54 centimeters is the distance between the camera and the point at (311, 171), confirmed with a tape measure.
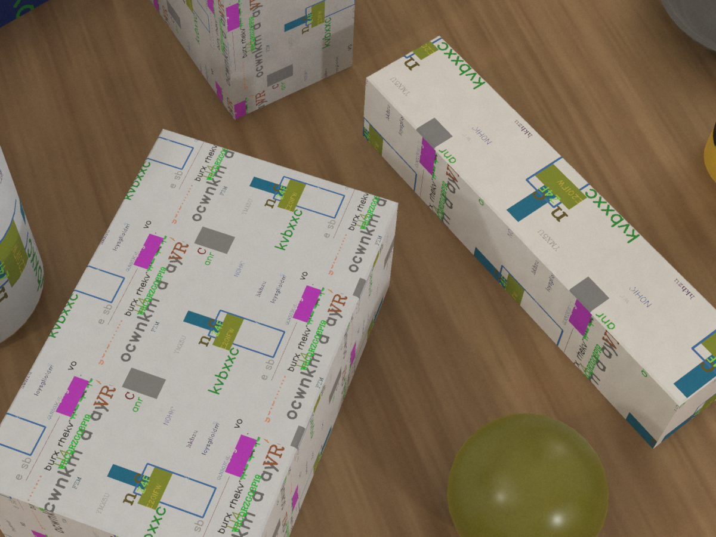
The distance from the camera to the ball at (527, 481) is 41 centimeters.
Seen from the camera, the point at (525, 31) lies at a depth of 58 centimeters.
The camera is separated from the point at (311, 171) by 54 centimeters.
